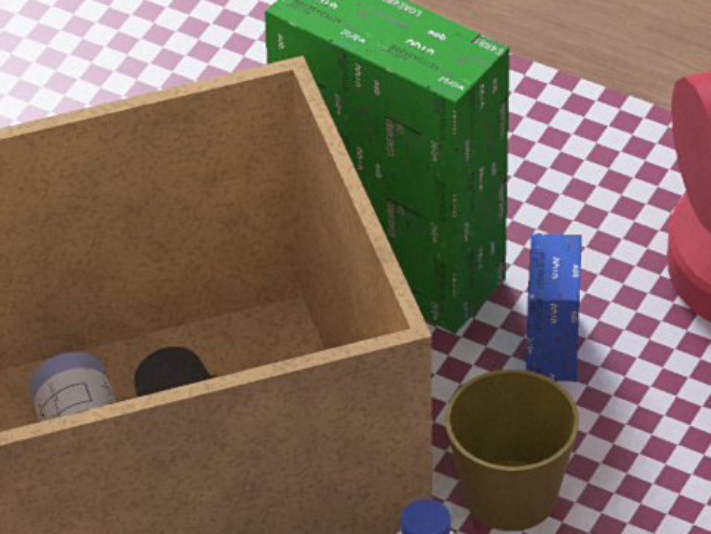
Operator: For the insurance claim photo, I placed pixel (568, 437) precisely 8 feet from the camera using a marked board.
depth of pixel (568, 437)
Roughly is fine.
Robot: 8 feet.
